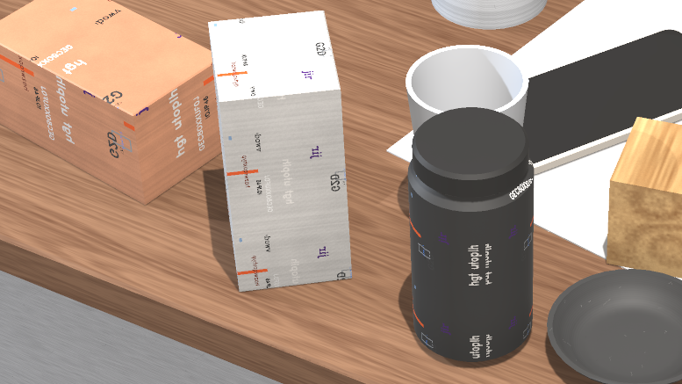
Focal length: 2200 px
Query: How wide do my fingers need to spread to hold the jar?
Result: 6.3 centimeters.
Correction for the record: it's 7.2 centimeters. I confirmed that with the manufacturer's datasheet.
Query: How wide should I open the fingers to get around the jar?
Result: 7.2 centimeters.
